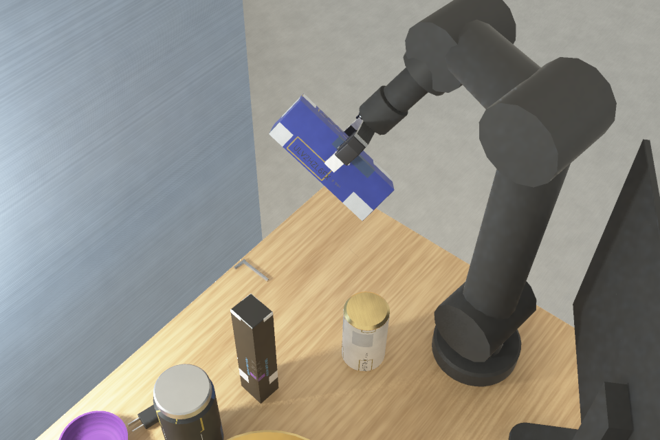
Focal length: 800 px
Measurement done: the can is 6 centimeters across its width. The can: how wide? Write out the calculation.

Real size ≈ 6.0 cm (your figure)
Answer: 6.0 cm
